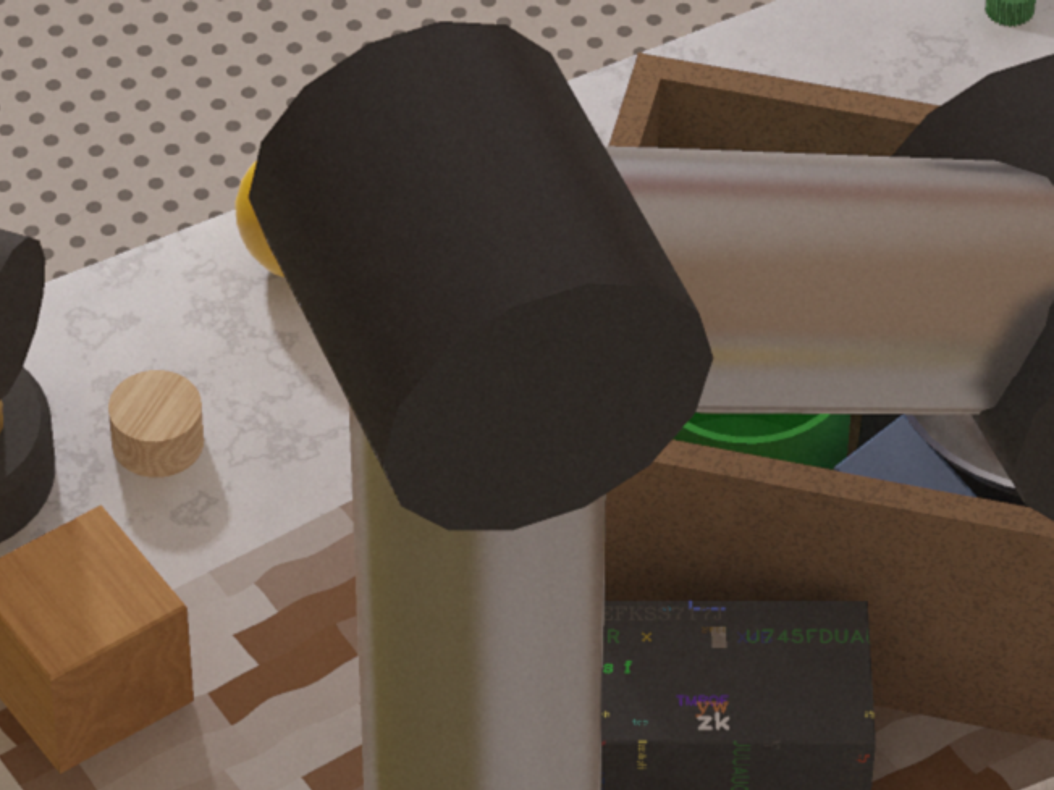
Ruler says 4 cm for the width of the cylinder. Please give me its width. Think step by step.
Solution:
Actual size = 4.0 cm (as stated)
So the width is 4.0 cm.
